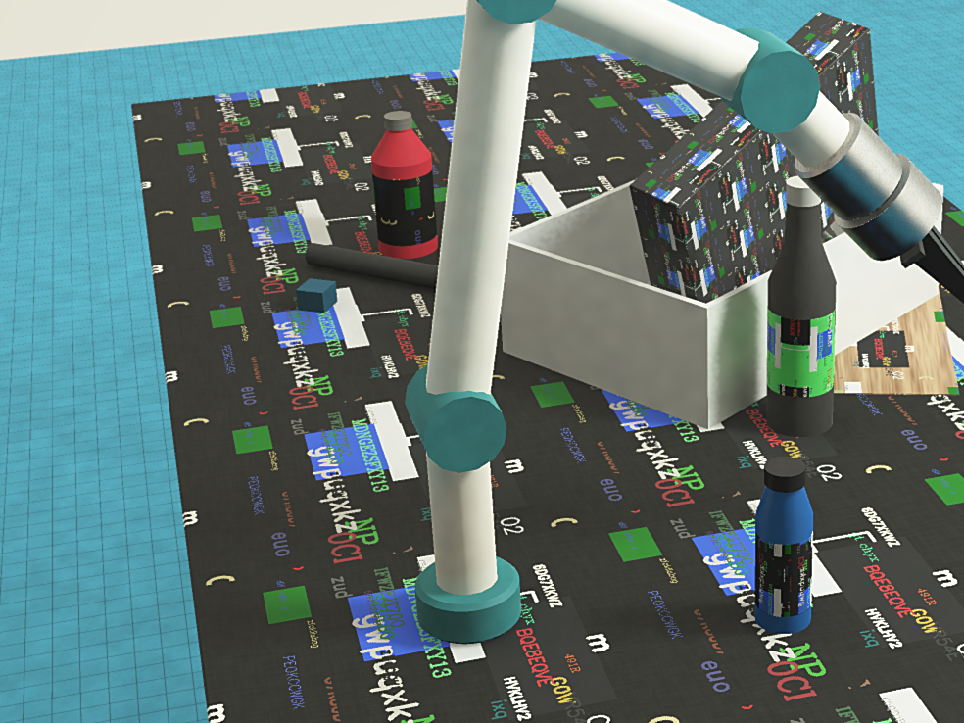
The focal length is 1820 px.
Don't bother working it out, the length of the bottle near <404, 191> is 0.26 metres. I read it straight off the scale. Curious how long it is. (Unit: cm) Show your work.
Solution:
Physical size = 26.0 cm (your figure)
There's nothing to calculate: the length is 26.0 cm.
